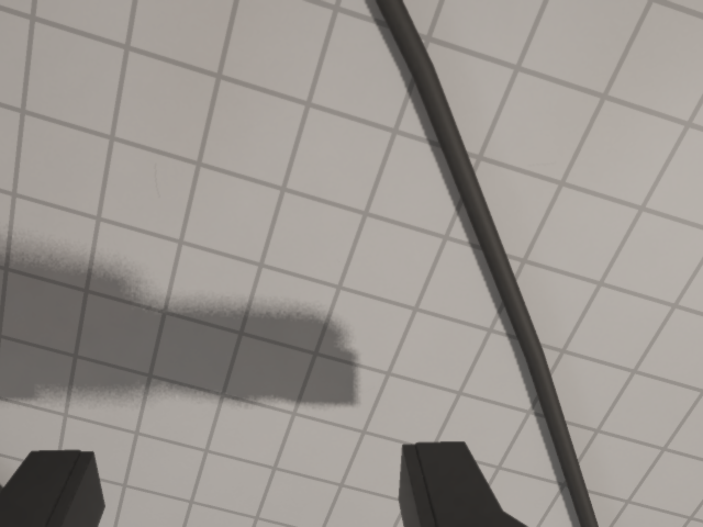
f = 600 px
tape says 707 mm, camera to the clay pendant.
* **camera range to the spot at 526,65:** 104 mm
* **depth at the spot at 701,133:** 109 mm
